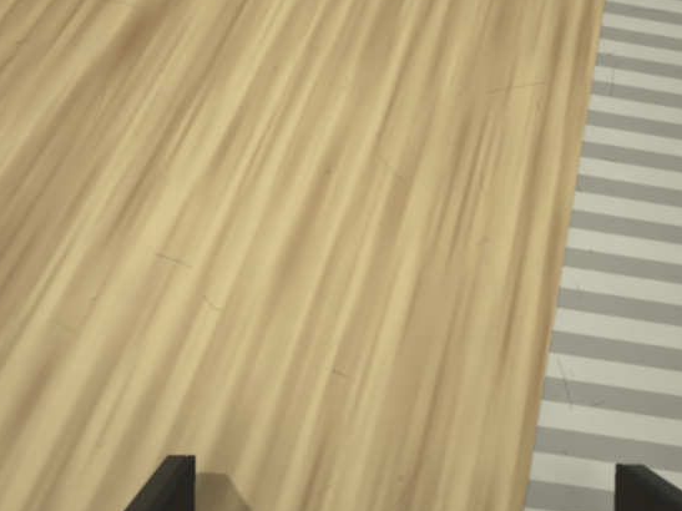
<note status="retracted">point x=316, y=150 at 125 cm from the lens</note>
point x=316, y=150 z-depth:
19 cm
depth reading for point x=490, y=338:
16.9 cm
